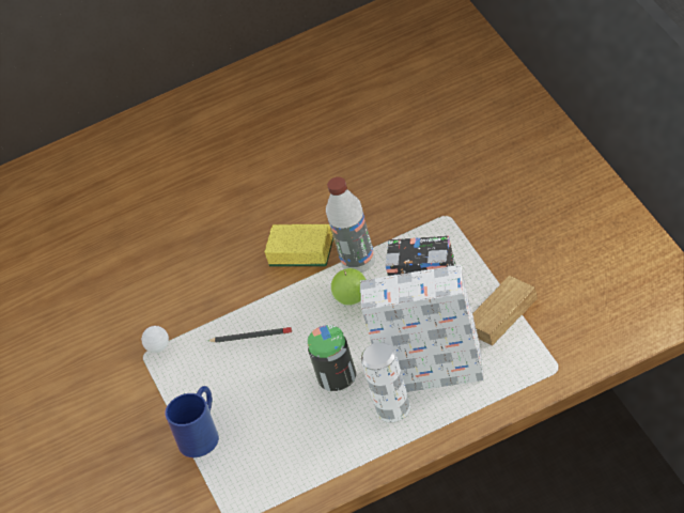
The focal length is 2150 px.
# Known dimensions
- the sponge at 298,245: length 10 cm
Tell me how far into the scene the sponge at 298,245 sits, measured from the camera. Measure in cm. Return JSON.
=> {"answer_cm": 329}
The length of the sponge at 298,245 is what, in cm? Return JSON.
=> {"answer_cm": 10}
